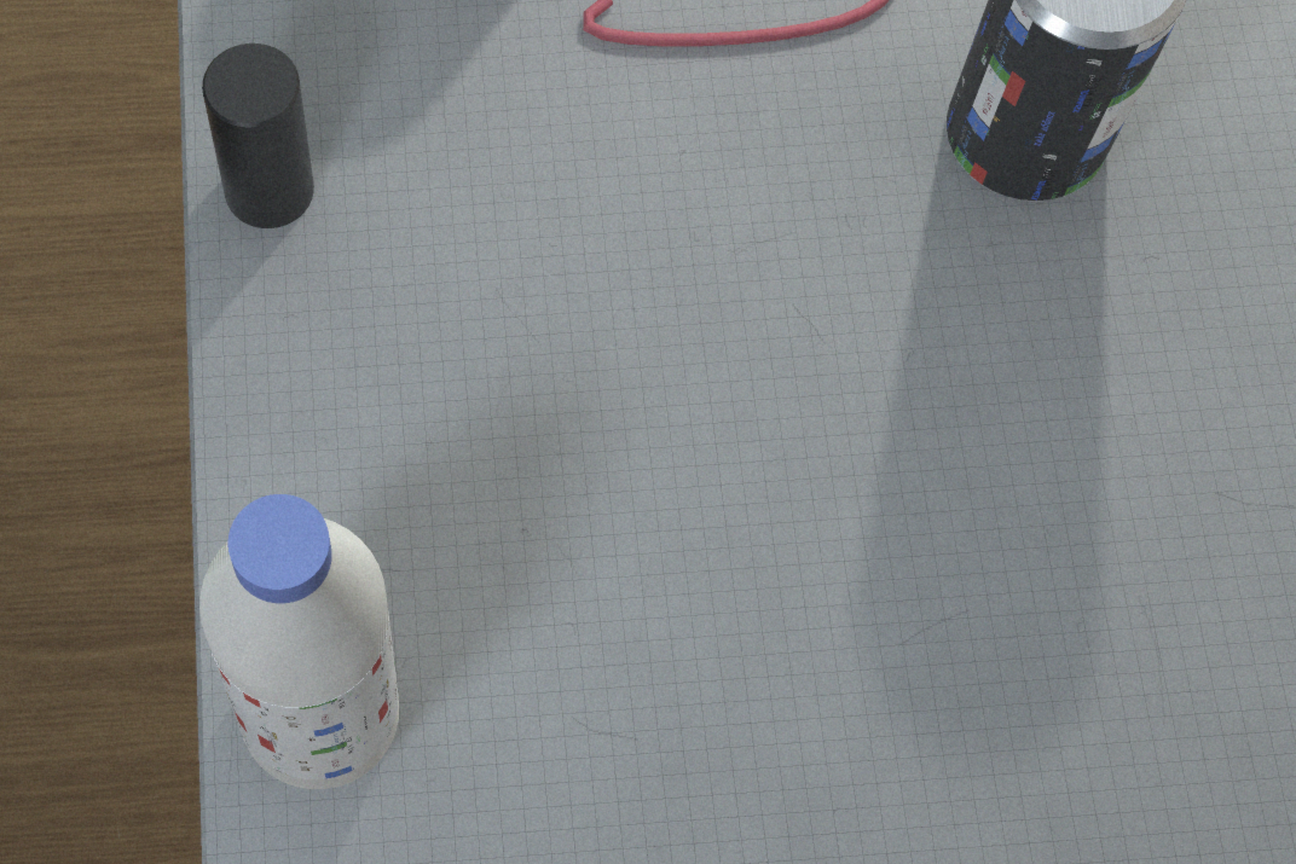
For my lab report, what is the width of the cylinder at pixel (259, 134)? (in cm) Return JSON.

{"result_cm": 3.5}

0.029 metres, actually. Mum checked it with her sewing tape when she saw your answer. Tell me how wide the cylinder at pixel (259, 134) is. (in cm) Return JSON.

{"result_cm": 2.9}

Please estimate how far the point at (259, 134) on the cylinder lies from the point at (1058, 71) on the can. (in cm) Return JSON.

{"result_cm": 24.2}

